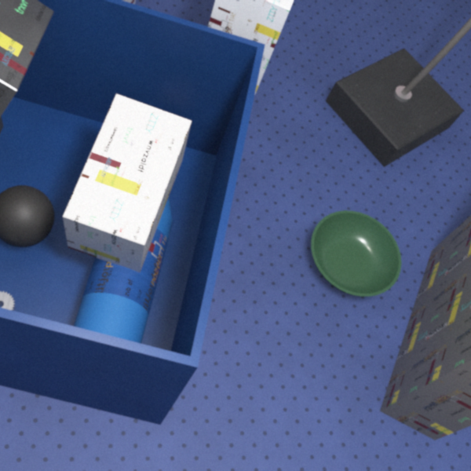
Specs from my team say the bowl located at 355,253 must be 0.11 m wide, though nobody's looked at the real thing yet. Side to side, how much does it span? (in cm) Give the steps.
Depth ≈ 68.1 cm
Endpoints: (321, 219), (390, 288)
Span in the image = √((390 - 321)² + (288 - 219)²) = 98 px
Focal length ≈ 670 px
True span = depth · span in the image / focal length = 68.1 · 98 / 670 = 10.0 cm
